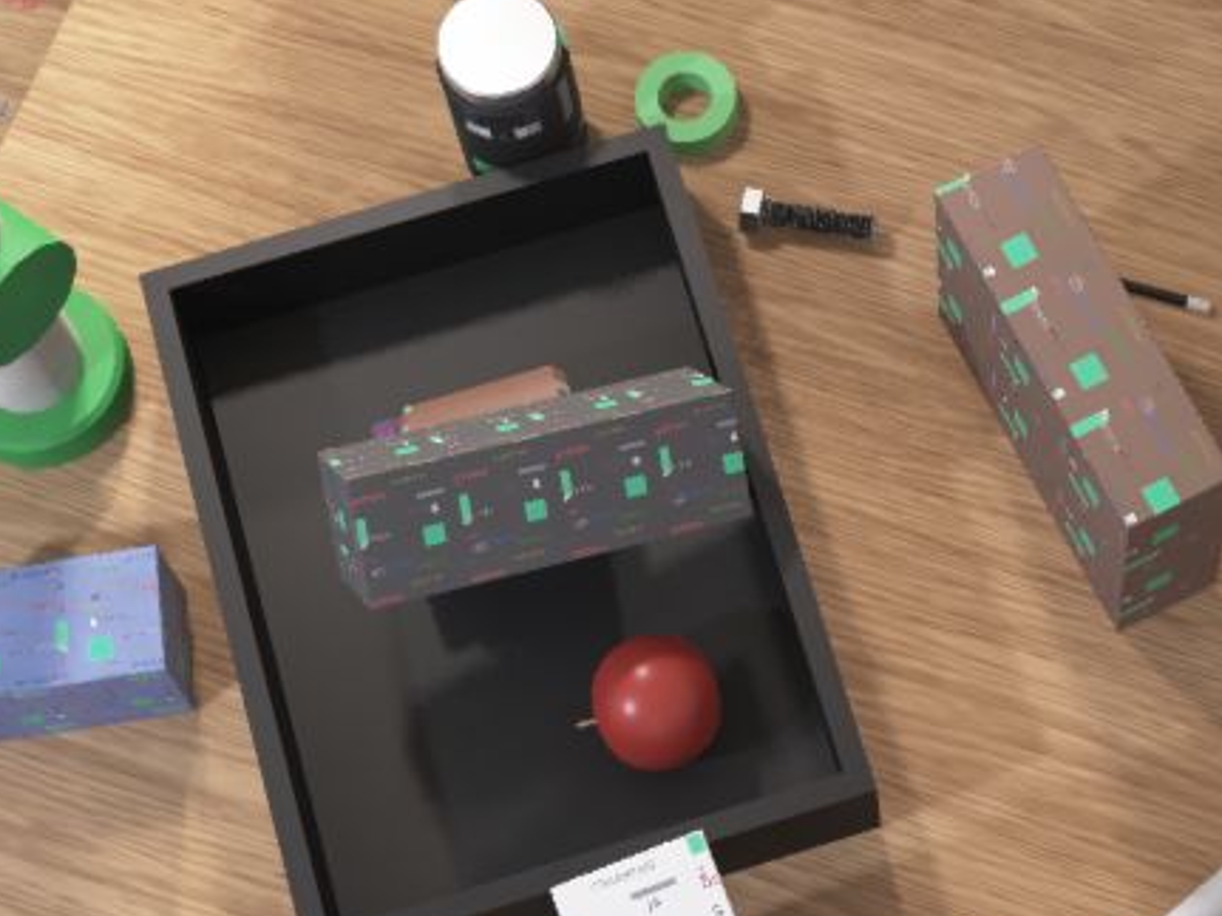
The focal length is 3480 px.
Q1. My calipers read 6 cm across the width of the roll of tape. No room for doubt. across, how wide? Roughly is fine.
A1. 6 cm

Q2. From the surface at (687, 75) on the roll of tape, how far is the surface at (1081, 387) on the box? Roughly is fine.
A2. 39 cm

